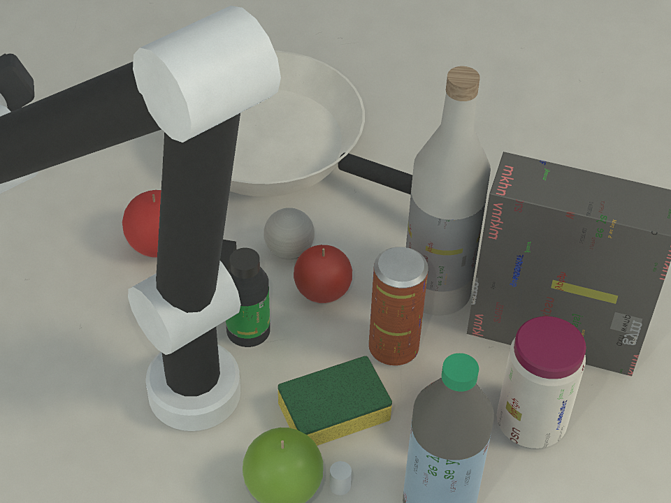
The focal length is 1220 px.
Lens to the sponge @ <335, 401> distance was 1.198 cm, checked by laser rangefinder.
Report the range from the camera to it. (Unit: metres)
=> I think there's been a mix-up: it looks like 1.198 m, not 1.198 cm.
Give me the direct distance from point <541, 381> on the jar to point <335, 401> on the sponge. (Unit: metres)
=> 0.206 m
